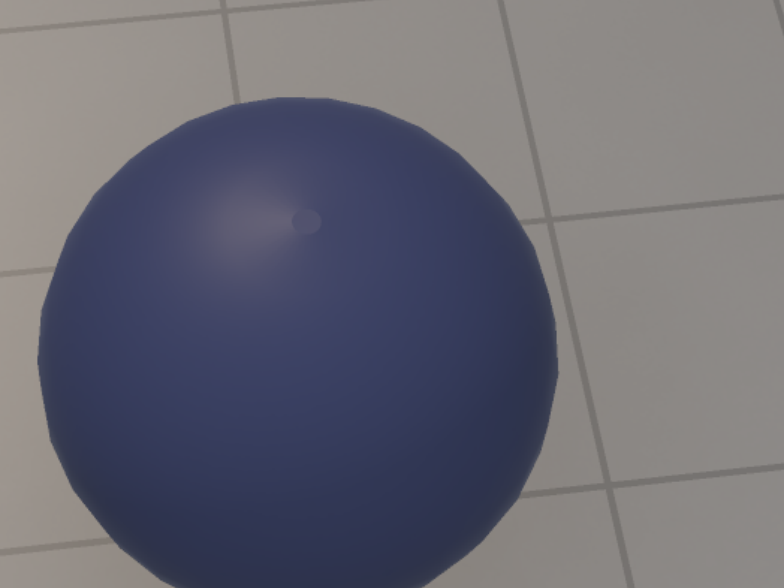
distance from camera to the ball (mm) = 226
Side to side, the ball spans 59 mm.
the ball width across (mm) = 59
